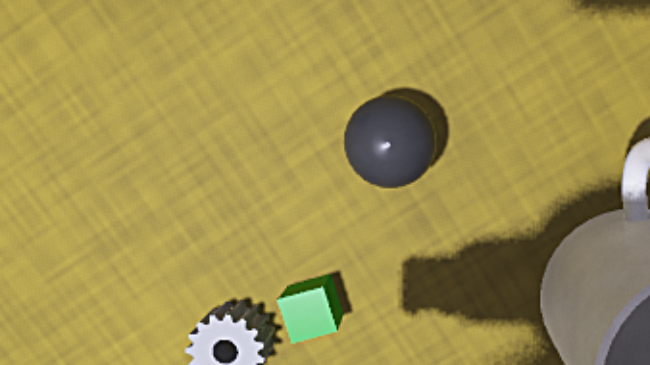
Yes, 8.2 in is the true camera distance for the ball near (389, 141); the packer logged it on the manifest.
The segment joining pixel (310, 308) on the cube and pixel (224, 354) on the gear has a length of 1.8 in.
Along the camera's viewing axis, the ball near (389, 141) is 8.2 in out.
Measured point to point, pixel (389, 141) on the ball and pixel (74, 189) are 5.6 in apart.
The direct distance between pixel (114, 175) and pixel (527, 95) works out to 6.9 in.
